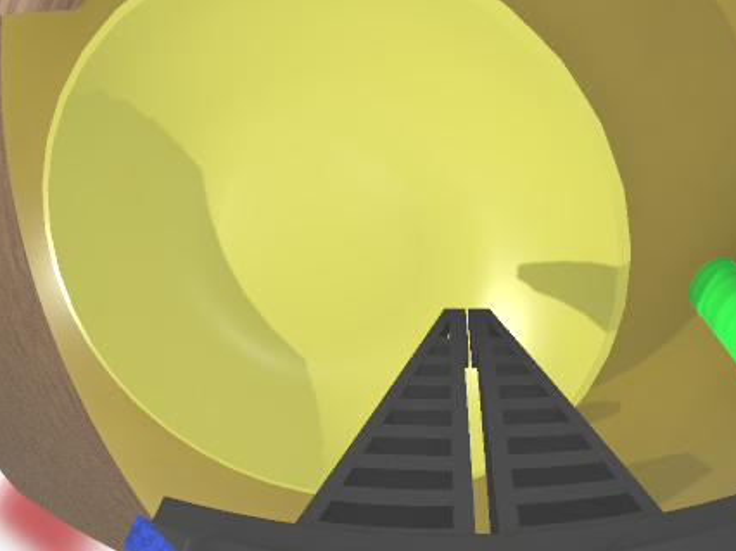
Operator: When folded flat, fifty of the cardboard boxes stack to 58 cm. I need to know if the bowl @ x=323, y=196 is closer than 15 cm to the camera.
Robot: yes
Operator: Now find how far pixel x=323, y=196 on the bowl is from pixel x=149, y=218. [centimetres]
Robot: 6 cm
